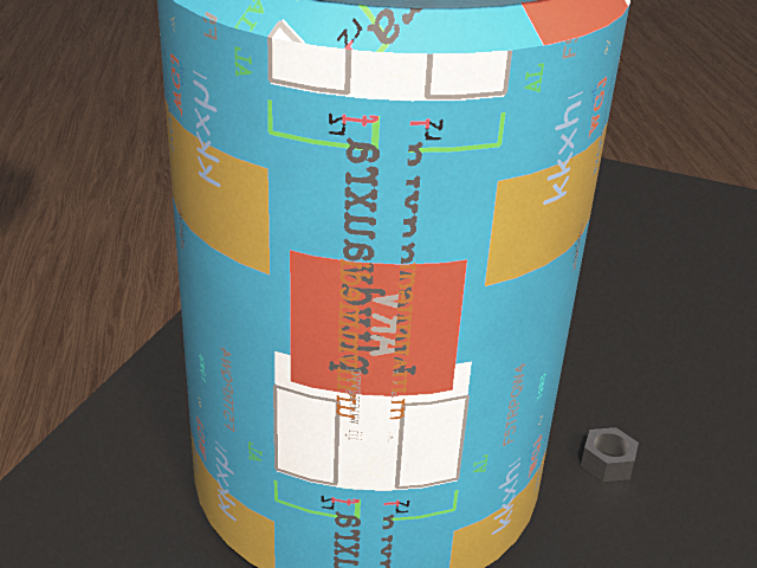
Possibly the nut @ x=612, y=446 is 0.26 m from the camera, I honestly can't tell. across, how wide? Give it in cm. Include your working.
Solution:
Distance ≈ 25.0 cm
Opposite edges: (584, 449), (634, 460)
Span in the image = √((634 − 584)² + (460 − 449)²) = 51 px
Focal length ≈ 980 px
Actual span = distance × span in the image ÷ focal length = 25.0 × 51 ÷ 980 = 1.3 cm
